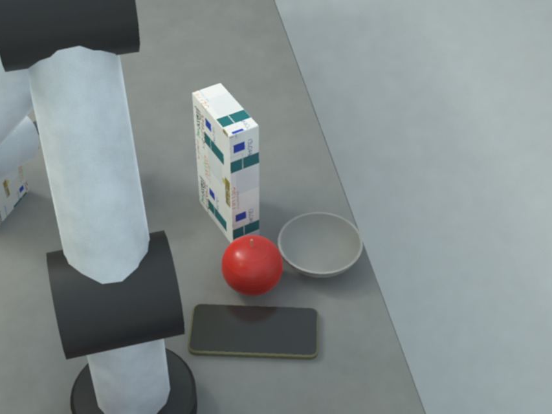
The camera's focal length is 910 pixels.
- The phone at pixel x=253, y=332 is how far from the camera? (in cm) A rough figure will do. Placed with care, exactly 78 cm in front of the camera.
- It's 78 cm away.
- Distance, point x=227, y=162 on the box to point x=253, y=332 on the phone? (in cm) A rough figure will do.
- It comes to 15 cm.
